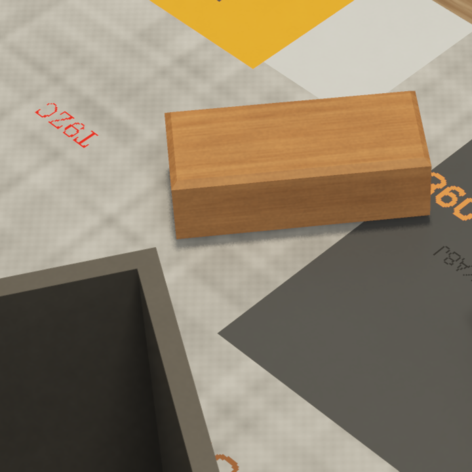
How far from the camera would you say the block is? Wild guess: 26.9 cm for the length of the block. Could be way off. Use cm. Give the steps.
Physical span ≈ 5.7 cm
Endpoints: (170, 175), (428, 152)
Span in pixels = sqrt((428 - 170)^2 + (175 - 152)^2) = 259 px
Focal length ≈ 2010 px
Depth = focal length * physical span / span in pixels = 2010 * 5.7 / 259 = 44.2 cm
